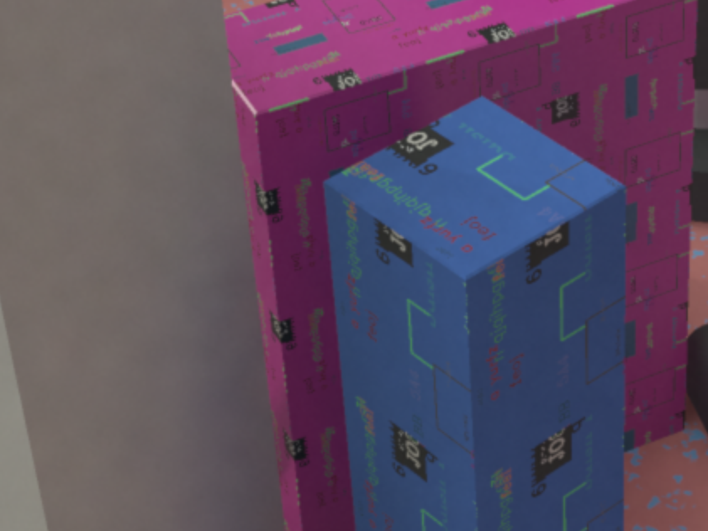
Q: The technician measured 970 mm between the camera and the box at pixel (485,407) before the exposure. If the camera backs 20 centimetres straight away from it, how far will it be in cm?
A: 117 centimetres.
